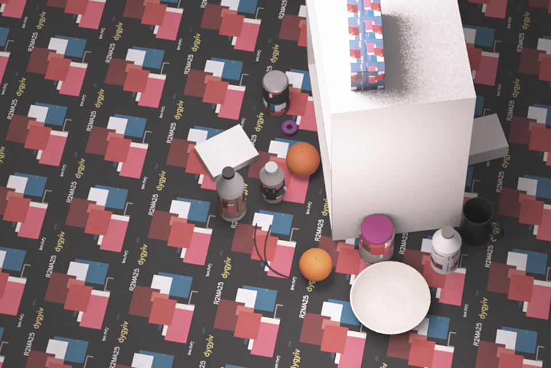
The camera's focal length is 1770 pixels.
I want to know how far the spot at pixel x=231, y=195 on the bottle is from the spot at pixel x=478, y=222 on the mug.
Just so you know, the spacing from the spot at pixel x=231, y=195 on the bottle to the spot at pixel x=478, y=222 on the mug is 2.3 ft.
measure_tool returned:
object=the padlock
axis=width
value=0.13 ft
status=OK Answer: 2.3 ft
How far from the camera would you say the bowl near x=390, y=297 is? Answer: roughly 15.9 ft
